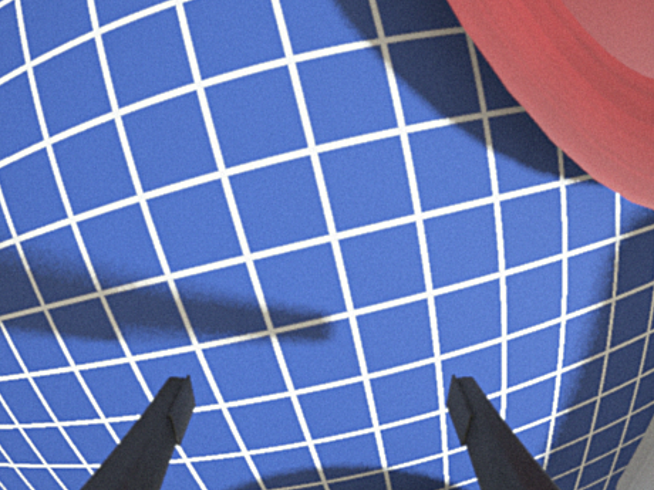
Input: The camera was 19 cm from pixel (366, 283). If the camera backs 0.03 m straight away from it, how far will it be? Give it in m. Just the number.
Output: 0.22
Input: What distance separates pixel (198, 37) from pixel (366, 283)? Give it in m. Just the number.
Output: 0.131
